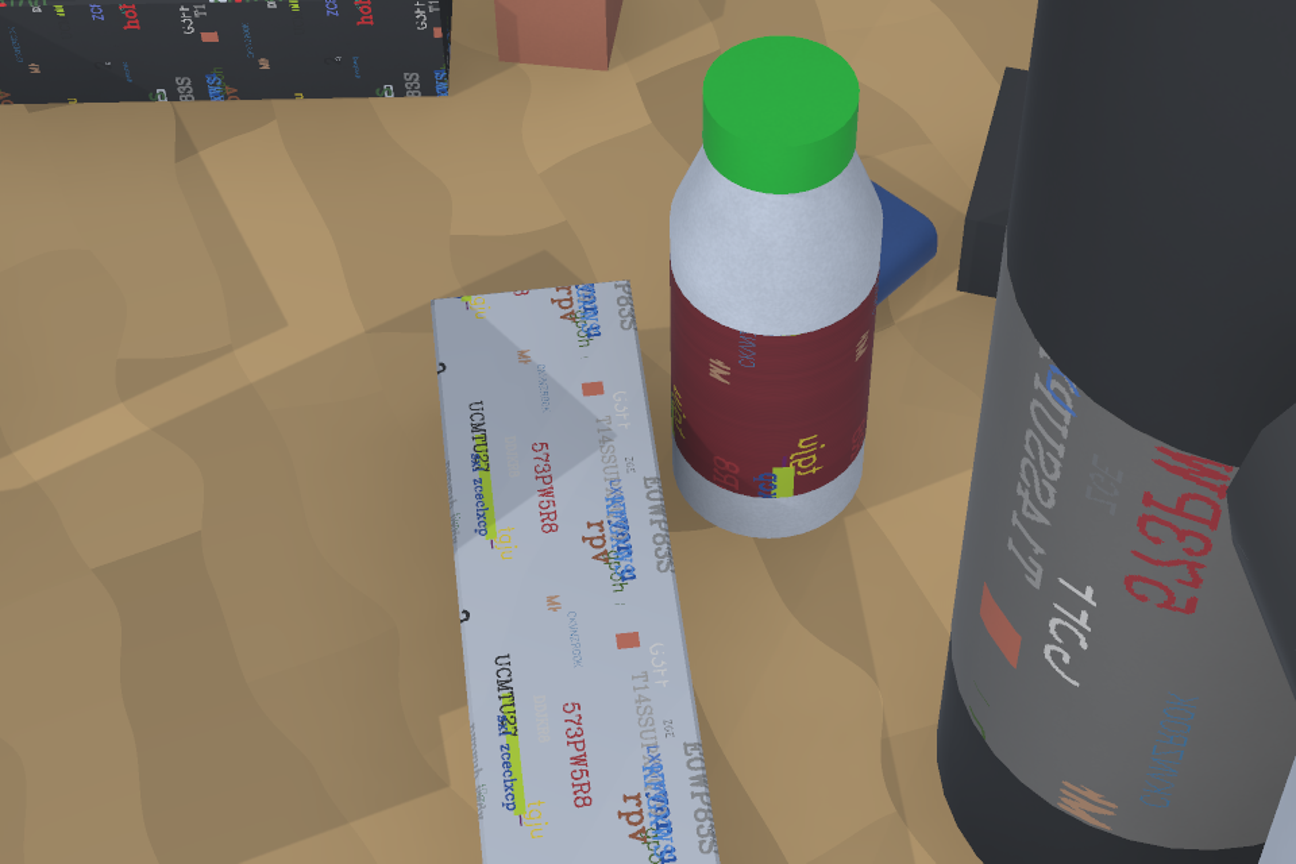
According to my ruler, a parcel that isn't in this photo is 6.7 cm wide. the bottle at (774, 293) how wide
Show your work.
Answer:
Depth ≈ 53.6 cm
Edge pixels: (670, 286), (878, 286)
Size in the image = 878 - 670 = 208 px
Focal length ≈ 2650 px
Physical size = depth * size in the image / focal length = 53.6 * 208 / 2650 = 4.2 cm
